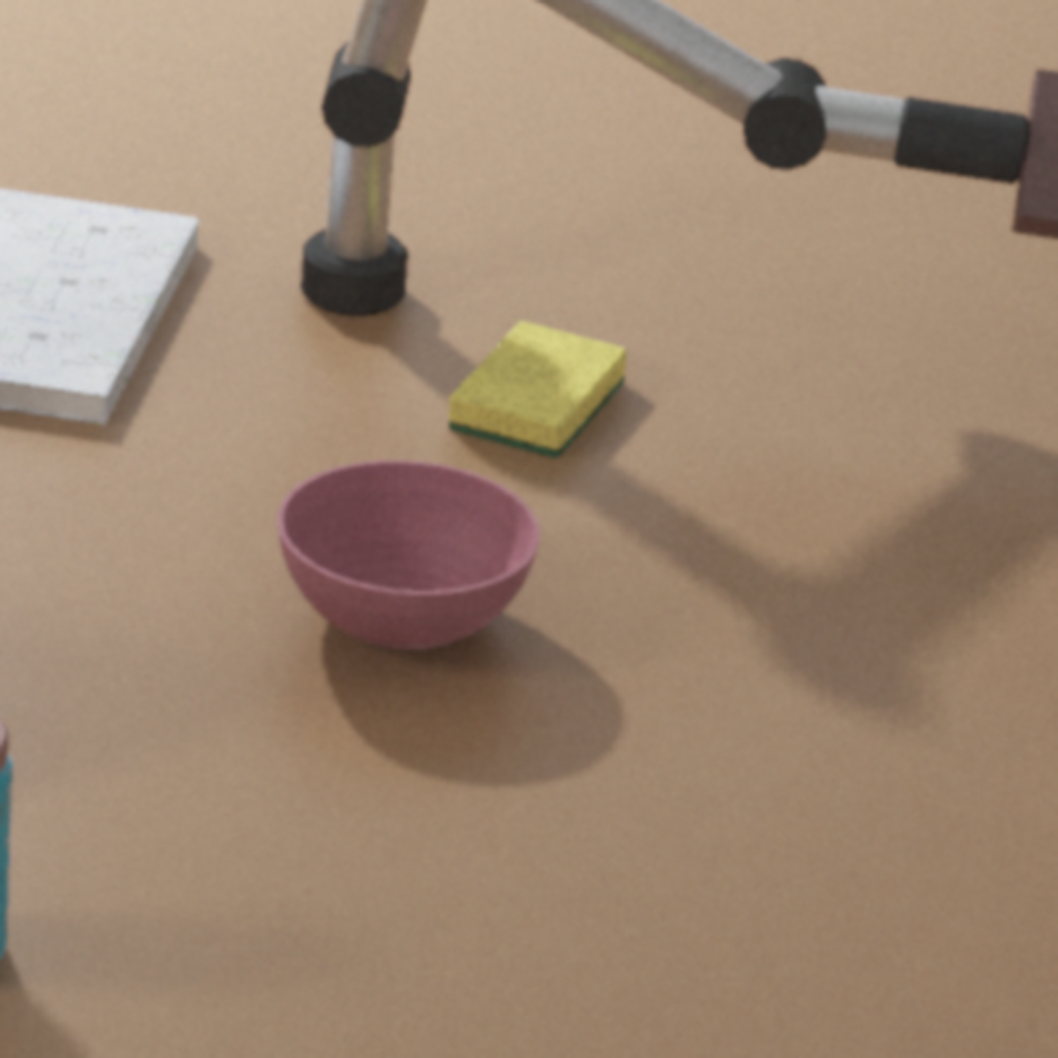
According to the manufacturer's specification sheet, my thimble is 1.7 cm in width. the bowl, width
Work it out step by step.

Depth ~ 268.6 cm
Edge pixels: (282, 555), (535, 555)
Apparent size = 535 - 282 = 253 px
Focal length ~ 4790 px
Physical size = depth * apparent size / focal length = 268.6 * 253 / 4790 = 14.2 cm
